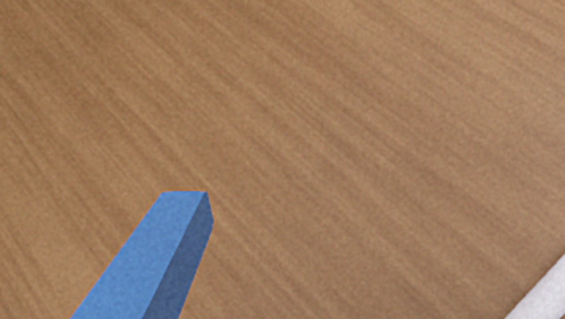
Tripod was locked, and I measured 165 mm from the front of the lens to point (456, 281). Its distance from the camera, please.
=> 165 mm
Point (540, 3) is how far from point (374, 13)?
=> about 56 mm
